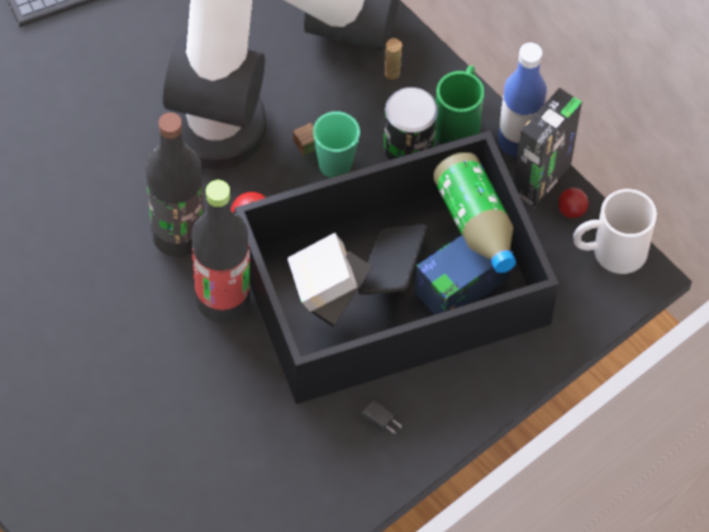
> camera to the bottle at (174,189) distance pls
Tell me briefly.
Somewhere near 371 cm.
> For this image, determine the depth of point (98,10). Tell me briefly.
Somewhere near 407 cm.
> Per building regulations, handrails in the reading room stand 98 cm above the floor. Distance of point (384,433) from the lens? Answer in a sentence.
I'd estimate 374 cm.
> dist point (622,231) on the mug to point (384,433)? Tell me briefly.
Approximately 47 cm.
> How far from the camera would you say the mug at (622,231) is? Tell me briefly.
About 390 cm from the camera.
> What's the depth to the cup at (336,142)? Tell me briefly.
394 cm.
